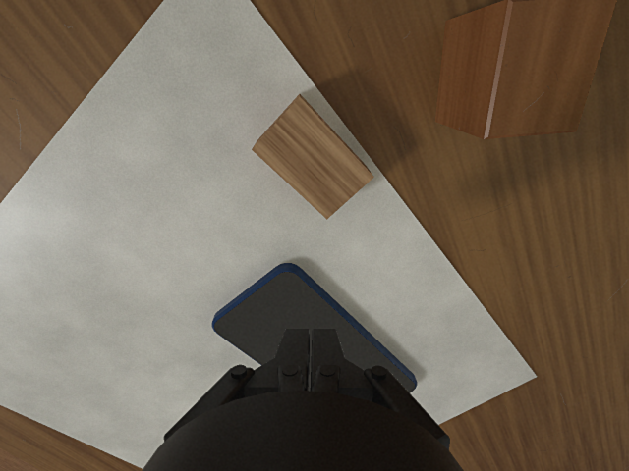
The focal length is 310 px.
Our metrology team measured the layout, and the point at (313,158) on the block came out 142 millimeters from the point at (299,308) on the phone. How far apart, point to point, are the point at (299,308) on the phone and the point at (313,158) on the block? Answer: 142 millimeters.
